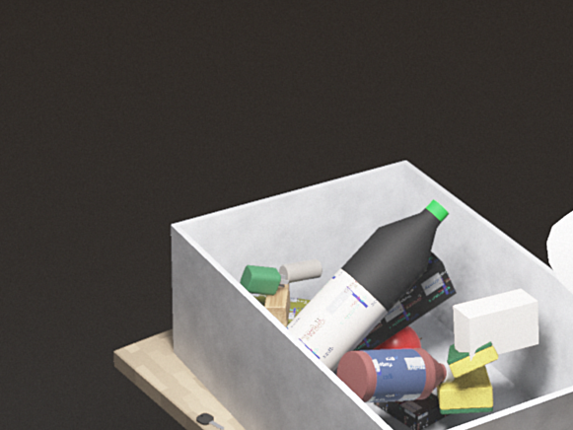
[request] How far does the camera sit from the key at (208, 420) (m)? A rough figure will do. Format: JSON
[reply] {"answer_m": 2.5}
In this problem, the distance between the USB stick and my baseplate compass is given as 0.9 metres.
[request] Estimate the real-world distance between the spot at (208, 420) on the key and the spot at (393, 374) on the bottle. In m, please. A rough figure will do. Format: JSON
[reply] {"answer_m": 0.3}
